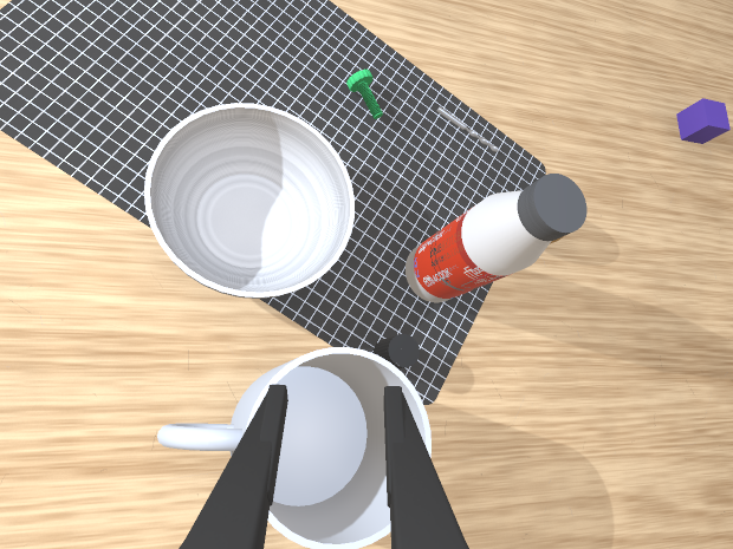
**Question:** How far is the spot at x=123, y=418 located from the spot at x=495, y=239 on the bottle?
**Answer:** ~8.9 inches

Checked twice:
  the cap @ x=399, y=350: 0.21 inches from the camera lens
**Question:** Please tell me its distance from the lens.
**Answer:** I think there's been a mix-up: it looks like 12.2 inches, not 0.21 inches.

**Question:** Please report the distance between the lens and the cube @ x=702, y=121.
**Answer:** ~18.3 inches

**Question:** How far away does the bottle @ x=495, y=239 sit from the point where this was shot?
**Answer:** ~10.3 inches

